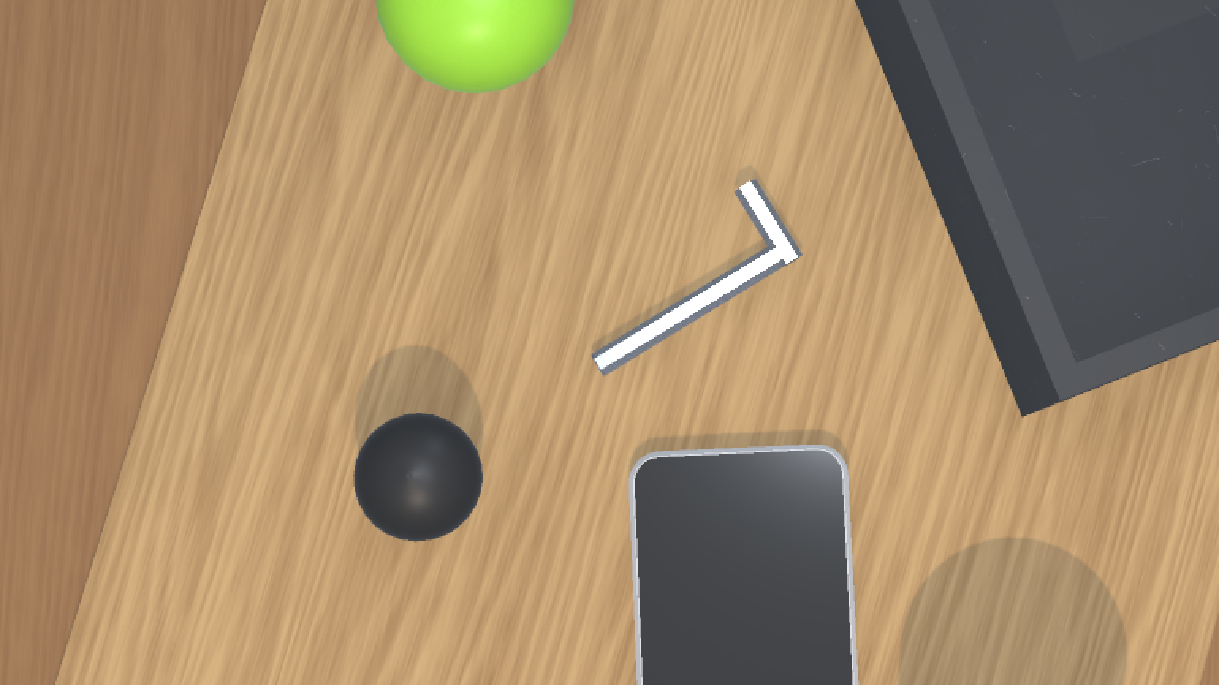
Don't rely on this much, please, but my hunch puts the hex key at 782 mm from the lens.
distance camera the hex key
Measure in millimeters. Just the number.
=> 883
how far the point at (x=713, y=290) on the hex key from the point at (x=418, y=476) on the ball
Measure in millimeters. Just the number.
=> 120
